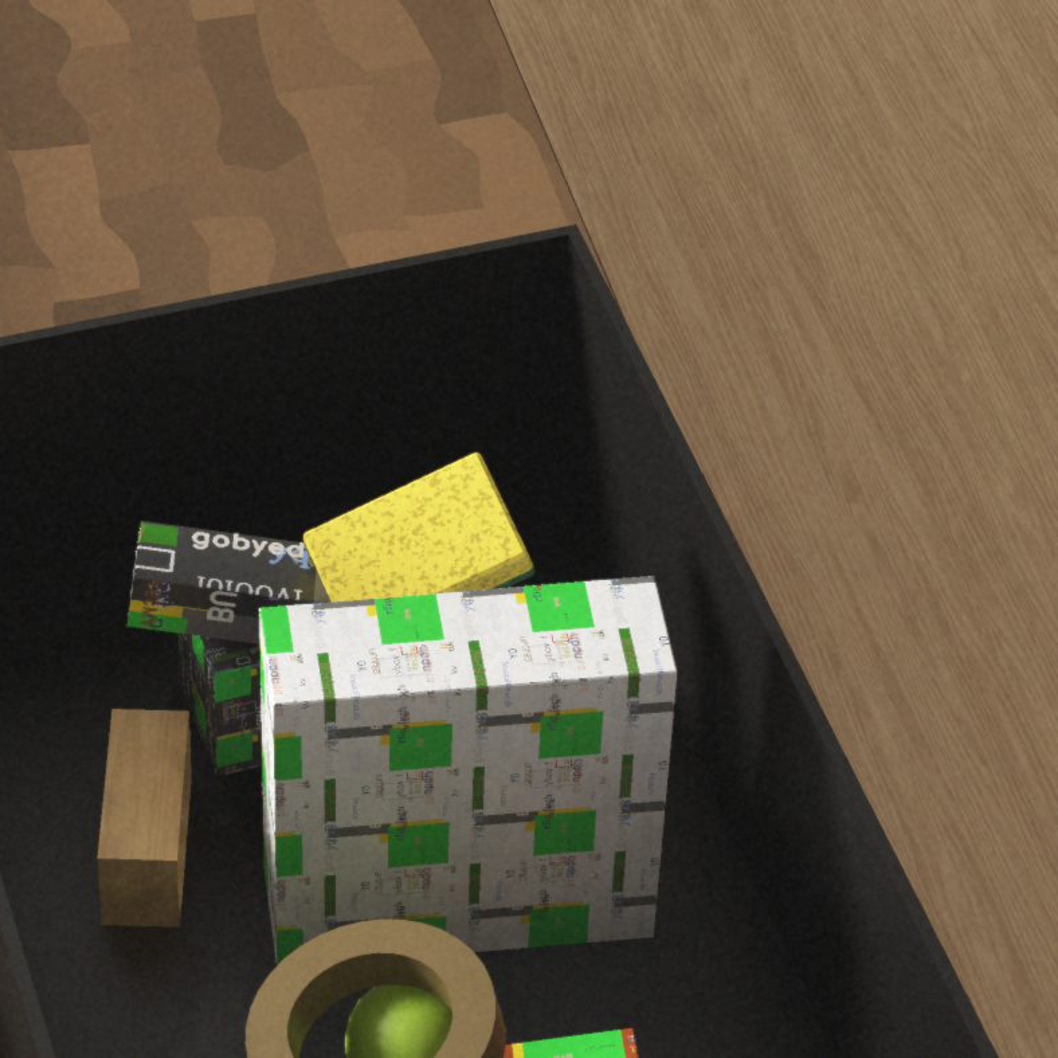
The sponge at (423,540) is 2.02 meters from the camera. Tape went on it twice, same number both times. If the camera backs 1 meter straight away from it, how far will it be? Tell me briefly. That would be 3.02 meters.
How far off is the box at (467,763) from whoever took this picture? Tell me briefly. The depth at the box at (467,763) is 1.94 meters.
